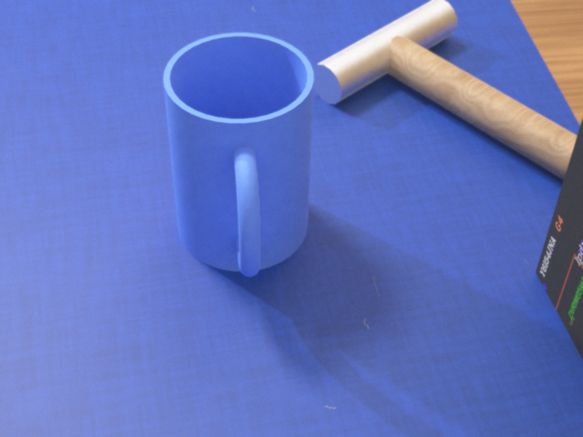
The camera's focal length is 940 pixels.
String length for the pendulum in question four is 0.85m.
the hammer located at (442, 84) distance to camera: 0.57m.
